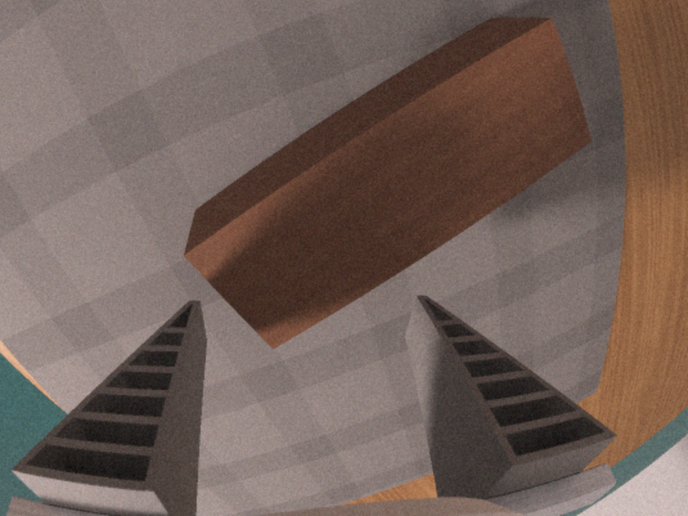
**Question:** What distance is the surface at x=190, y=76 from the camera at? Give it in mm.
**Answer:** Maybe 99 millimetres.

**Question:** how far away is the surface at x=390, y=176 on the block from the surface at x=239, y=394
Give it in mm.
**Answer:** Around 110 millimetres, point to point.

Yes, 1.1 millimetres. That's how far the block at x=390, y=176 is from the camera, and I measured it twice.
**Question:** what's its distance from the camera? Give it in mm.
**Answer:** Roughly 95 millimetres. The 1.1 millimetres figure must have the wrong number or unit.

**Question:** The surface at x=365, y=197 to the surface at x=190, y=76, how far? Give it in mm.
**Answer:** About 57 millimetres, straight-line.

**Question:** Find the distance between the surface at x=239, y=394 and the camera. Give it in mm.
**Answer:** Approximately 158 millimetres.

